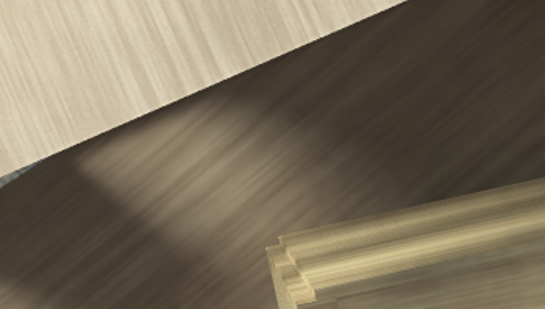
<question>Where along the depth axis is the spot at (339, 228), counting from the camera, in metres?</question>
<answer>That's 1.63 m.</answer>
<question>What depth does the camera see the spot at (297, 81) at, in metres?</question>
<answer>Its depth is about 1.68 m.</answer>
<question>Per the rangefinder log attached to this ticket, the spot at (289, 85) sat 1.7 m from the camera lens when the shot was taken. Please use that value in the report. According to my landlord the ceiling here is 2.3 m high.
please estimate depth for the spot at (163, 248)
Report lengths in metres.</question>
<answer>That's 1.7 m.</answer>
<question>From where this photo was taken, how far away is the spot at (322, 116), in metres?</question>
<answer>The depth is 1.7 m.</answer>
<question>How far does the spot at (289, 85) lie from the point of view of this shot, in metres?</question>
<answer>1.7 m from the camera.</answer>
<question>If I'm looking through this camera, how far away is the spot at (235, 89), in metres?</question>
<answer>1.7 m from the camera.</answer>
